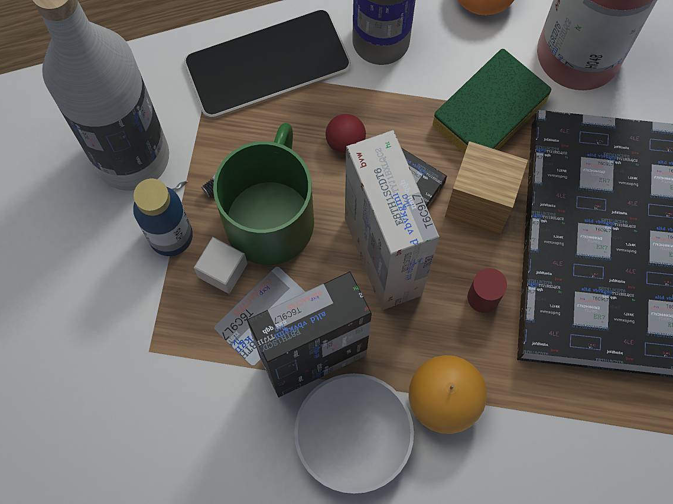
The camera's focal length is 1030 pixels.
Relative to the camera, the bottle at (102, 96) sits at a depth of 0.835 metres.
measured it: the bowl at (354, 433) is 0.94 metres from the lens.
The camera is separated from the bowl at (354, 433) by 0.94 metres.
